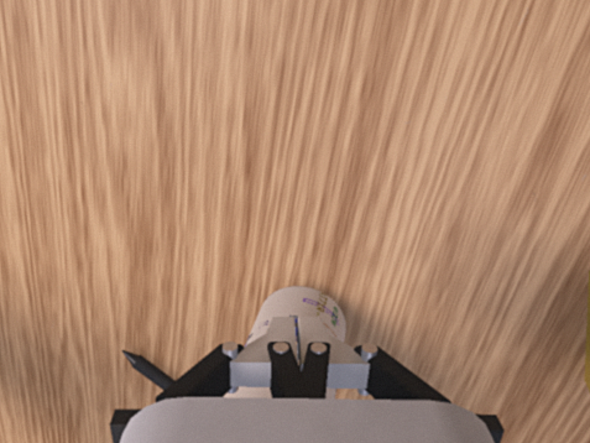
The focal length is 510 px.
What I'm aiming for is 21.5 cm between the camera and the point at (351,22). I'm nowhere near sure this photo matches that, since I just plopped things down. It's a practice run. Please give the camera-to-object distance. 23.8 cm
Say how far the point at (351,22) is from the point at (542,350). 20.5 cm
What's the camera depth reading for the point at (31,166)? 30.2 cm
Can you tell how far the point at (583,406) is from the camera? 30.1 cm
